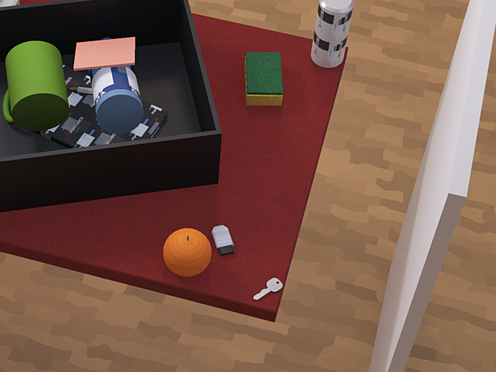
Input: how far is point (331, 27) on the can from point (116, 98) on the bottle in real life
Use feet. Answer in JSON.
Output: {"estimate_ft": 1.2}
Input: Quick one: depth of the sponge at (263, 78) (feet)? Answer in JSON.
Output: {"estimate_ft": 6.1}
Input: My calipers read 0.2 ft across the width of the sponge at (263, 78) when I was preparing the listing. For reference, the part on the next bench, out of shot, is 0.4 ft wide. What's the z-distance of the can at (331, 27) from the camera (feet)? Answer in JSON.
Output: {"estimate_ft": 6.3}
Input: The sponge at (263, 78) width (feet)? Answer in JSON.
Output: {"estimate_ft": 0.2}
